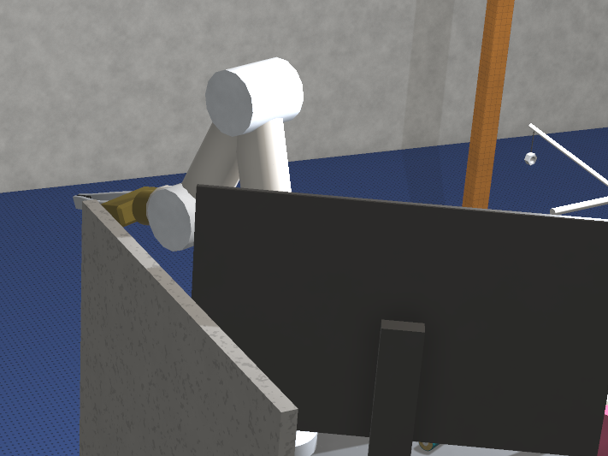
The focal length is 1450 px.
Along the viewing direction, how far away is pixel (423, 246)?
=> 1.81 metres
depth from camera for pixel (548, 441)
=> 1.91 metres
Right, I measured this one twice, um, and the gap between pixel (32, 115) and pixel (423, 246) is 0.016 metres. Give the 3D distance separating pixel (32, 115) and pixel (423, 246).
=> About 3.01 metres, going by the photo. Is 0.016 metres a typo?
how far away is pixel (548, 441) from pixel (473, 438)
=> 0.1 metres
